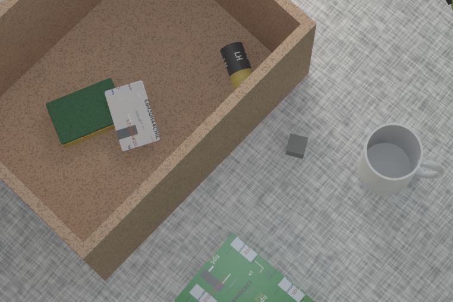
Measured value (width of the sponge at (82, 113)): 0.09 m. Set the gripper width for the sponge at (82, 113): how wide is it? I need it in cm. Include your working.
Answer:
Real span = 9.0 cm (given)
So the width is 9.0 cm.
